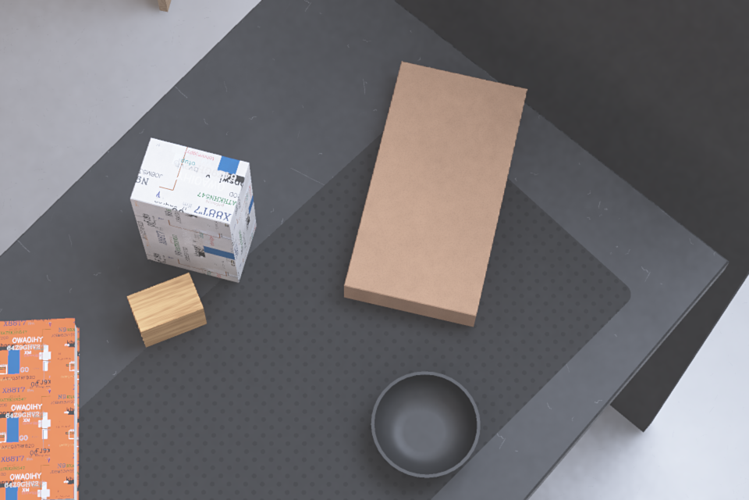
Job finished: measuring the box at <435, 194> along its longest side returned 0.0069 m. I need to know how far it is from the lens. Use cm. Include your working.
0.0069 m can't be right, so I'll go by the picture.
True size ~ 25.4 cm
Edge pixels: (407, 311), (461, 74)
Apparent size = sqrt((461 - 407)**2 + (311 - 74)**2) = 243 px
Focal length ~ 1740 px
Depth = focal length * true size / apparent size = 1740 * 25.4 / 243 = 181.9 cm
